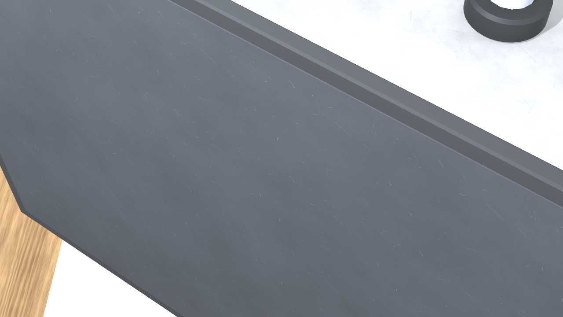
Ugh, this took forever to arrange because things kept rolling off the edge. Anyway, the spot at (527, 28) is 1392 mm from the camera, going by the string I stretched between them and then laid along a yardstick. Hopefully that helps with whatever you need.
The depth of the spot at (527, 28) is 1392 mm.
